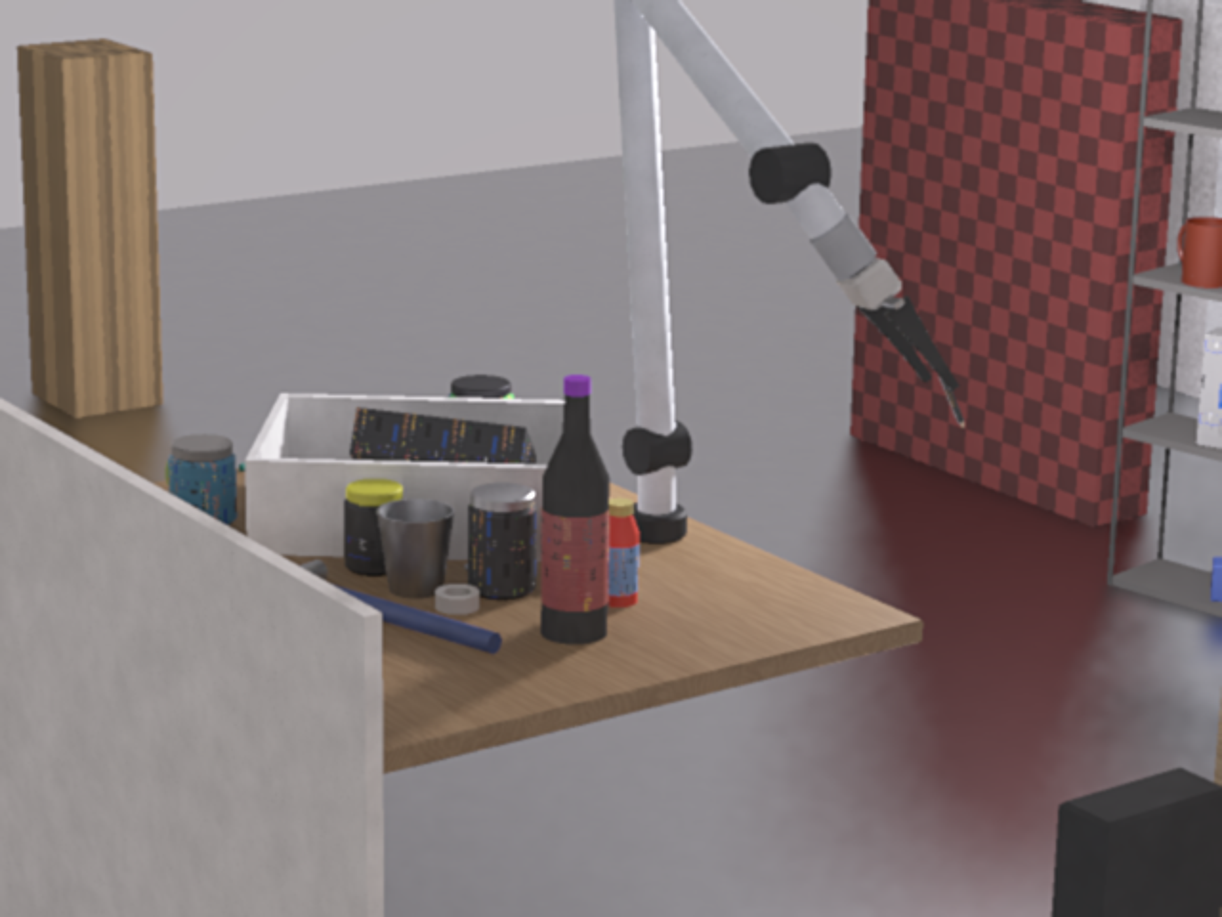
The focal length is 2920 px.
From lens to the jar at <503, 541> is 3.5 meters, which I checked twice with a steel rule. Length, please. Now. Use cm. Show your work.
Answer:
Depth ≈ 350.0 cm (from the question)
Edge pixels: (502, 484), (502, 598)
Apparent size = 598 − 484 = 114 px
Actual size = depth × apparent size / focal length = 350.0 × 114 / 2920 = 13.7 cm
